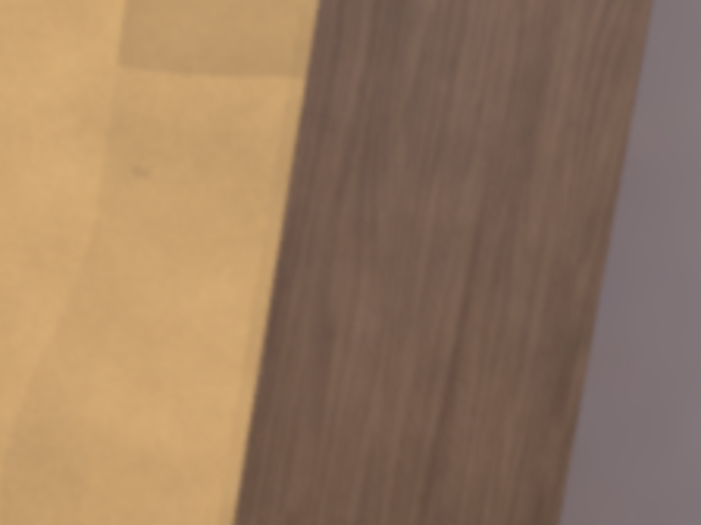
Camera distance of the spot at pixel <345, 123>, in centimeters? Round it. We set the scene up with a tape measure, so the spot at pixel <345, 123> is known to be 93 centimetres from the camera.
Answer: 93 centimetres
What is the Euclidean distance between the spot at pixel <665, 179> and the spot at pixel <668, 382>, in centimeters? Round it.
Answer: 16 centimetres
